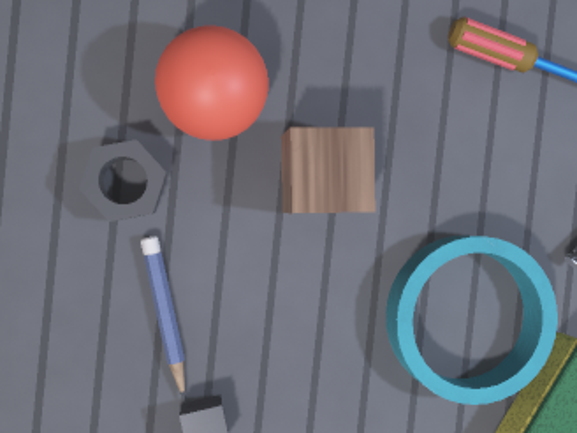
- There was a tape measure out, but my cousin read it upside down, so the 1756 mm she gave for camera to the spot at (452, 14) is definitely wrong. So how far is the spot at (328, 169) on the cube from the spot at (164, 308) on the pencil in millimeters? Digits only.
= 116
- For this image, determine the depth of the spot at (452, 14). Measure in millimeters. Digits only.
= 403
